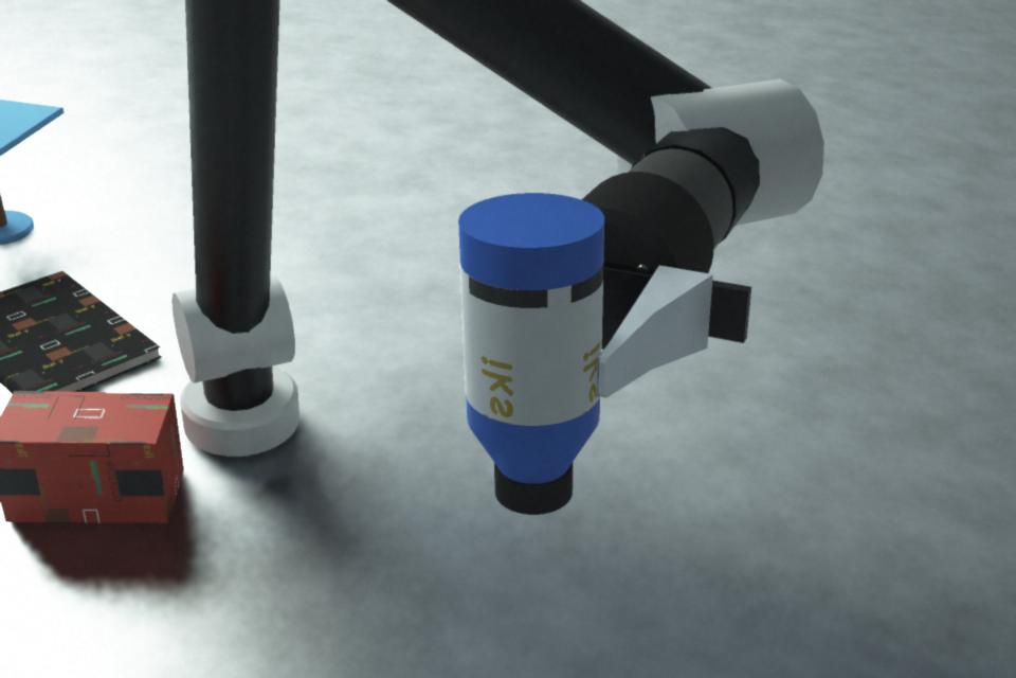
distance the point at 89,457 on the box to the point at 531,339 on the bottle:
0.549 m
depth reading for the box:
0.809 m
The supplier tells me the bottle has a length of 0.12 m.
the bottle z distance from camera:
0.372 m
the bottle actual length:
0.12 m
